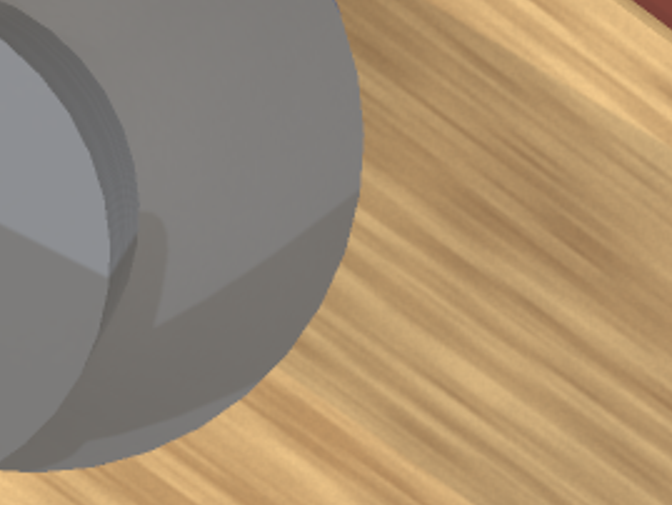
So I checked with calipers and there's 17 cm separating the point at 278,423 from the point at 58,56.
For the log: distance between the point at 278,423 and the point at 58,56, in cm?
17 cm

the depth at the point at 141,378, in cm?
11.6 cm

